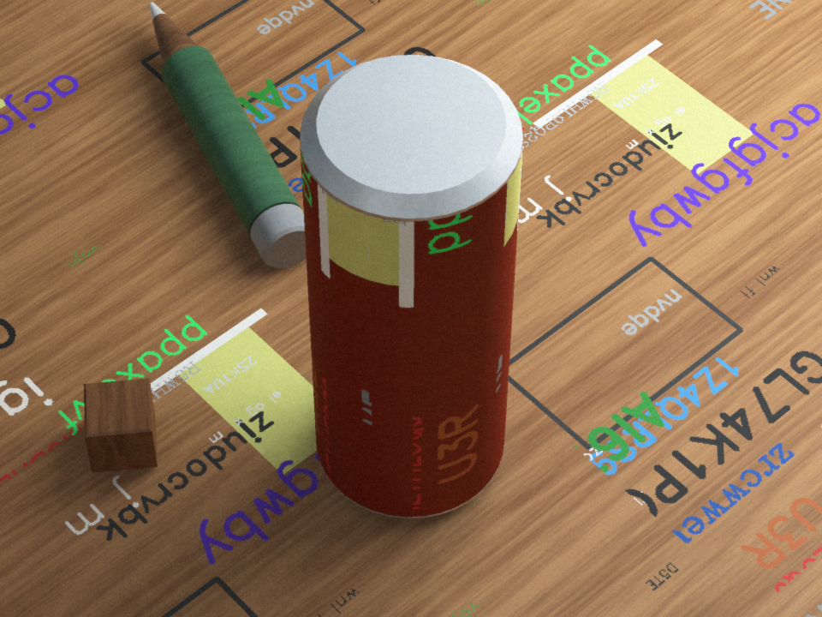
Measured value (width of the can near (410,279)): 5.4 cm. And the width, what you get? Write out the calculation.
Physical size: about 5.4 cm (as stated)
So the width is 5.4 cm.
